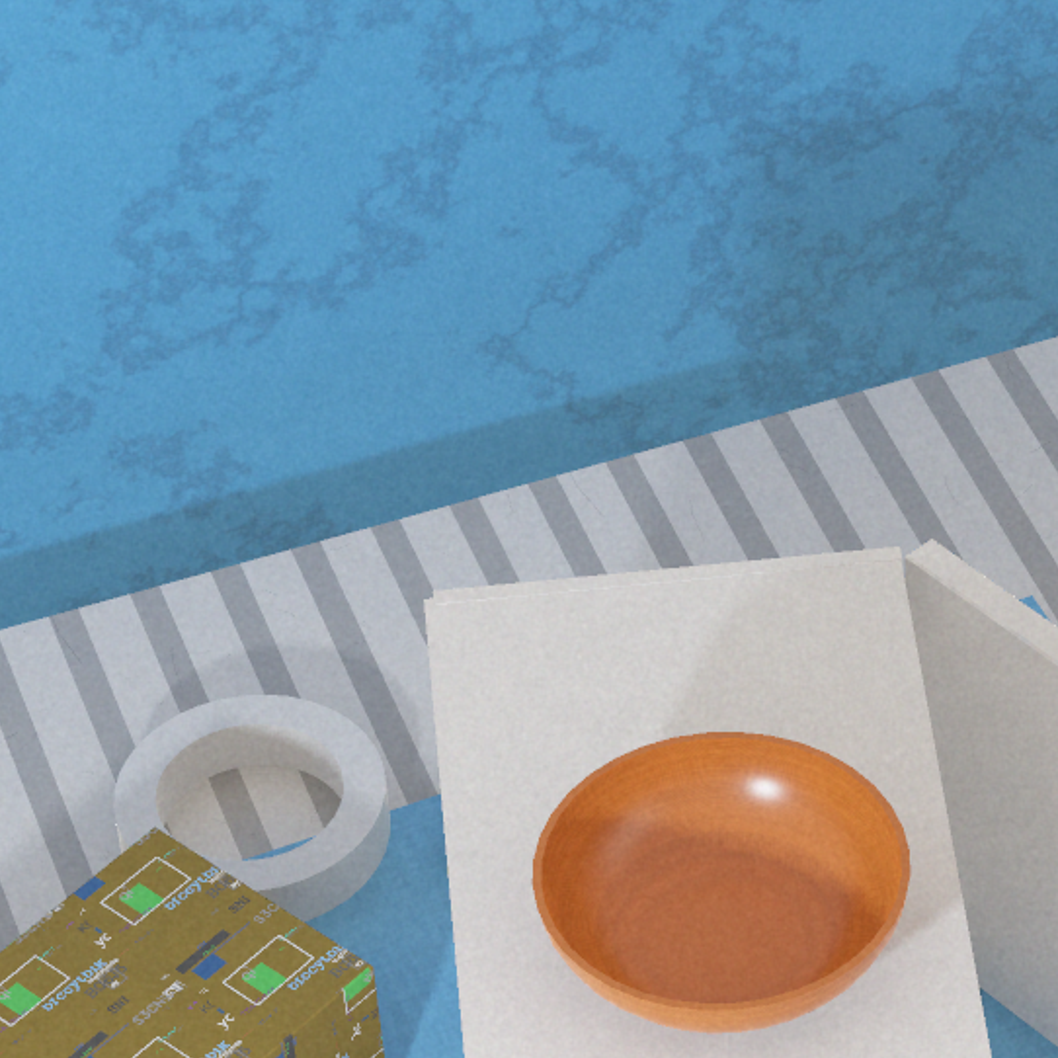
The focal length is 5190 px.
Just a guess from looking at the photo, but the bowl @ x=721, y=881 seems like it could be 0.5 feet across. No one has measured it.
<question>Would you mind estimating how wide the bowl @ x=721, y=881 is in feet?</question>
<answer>0.4</answer>
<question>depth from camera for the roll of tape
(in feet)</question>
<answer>7</answer>
